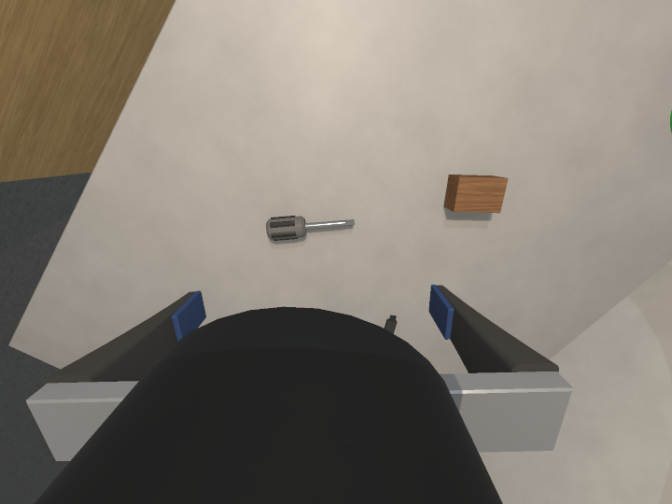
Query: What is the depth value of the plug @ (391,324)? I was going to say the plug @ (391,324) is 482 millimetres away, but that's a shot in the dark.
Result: 368 millimetres
